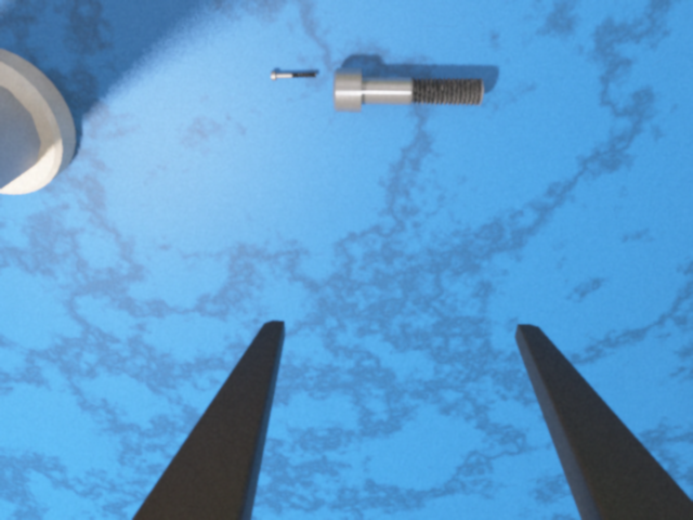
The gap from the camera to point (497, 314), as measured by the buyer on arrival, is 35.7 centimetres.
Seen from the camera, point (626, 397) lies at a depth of 39.2 centimetres.
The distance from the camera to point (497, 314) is 35.7 centimetres.
